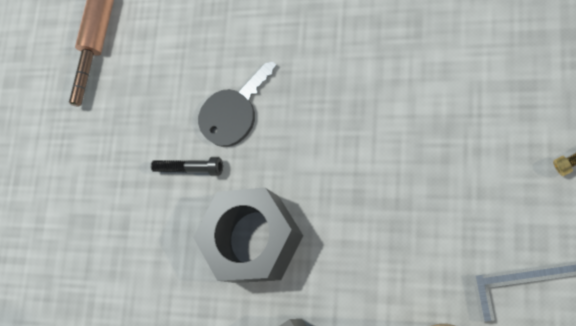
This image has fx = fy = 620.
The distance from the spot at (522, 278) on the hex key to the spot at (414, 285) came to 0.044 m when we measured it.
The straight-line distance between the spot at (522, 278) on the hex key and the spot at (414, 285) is 0.044 m.
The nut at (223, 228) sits 0.278 m from the camera.
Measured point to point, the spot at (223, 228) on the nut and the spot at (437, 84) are 0.117 m apart.
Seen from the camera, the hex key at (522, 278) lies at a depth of 0.244 m.
